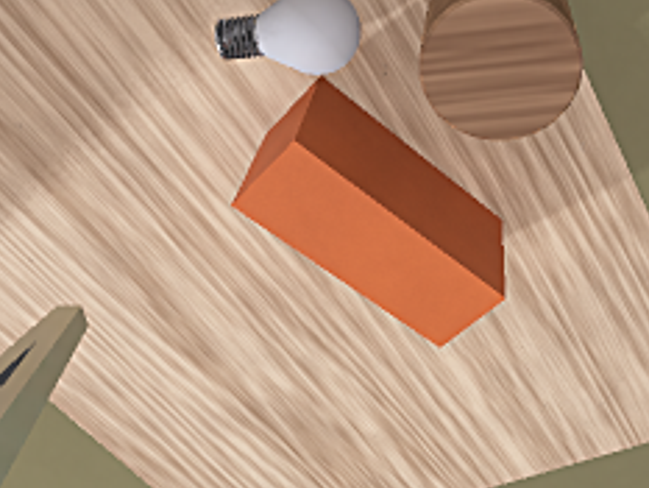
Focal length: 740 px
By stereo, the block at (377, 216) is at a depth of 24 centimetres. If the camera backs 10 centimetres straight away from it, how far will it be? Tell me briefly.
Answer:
Going by the figure you gave, it's 34 centimetres.
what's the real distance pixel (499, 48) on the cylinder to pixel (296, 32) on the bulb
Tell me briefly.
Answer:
I get 6.2 centimetres.
